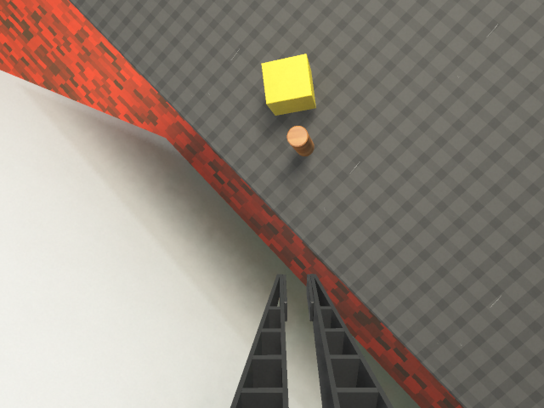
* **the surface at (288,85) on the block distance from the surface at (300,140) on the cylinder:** 57 mm
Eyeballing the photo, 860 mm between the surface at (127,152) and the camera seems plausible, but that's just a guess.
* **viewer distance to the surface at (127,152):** 837 mm
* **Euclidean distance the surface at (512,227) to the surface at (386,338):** 845 mm
